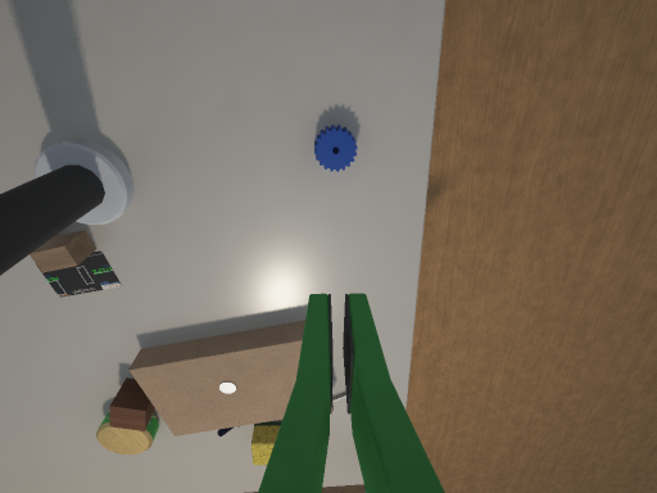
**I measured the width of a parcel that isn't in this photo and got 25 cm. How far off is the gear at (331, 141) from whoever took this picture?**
34 cm

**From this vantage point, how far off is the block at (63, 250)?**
36.8 cm

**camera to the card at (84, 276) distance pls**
42.9 cm

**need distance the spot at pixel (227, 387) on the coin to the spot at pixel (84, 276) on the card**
23.7 cm

